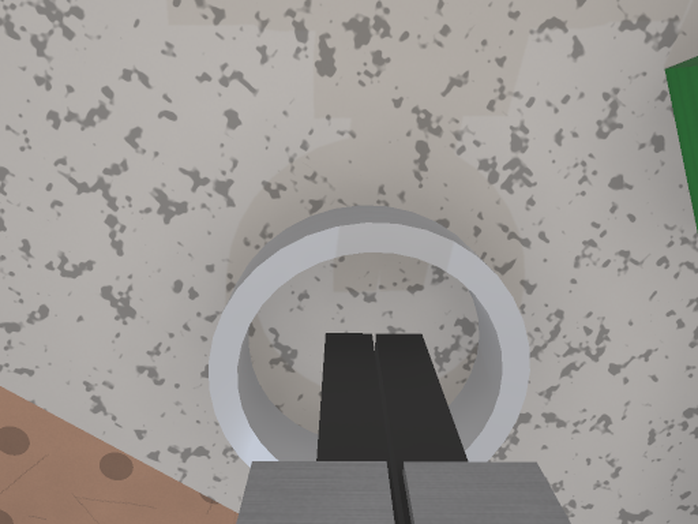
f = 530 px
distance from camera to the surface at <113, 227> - 160 millimetres
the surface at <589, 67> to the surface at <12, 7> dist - 160 millimetres
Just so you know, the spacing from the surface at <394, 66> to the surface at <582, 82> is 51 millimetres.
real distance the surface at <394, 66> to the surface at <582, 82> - 51 millimetres
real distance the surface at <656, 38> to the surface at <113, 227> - 155 millimetres
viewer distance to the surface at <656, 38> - 140 millimetres
